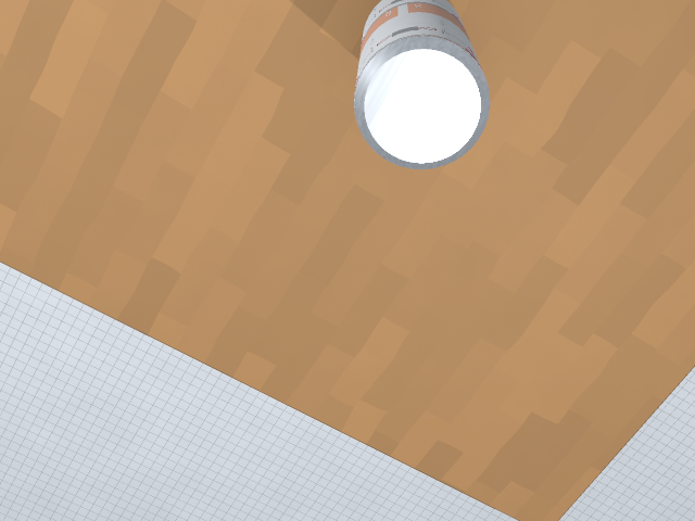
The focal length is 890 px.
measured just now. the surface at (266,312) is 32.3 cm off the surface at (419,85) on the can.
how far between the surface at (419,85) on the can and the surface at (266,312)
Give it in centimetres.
32.3 cm
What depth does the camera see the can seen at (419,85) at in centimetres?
about 46.9 cm
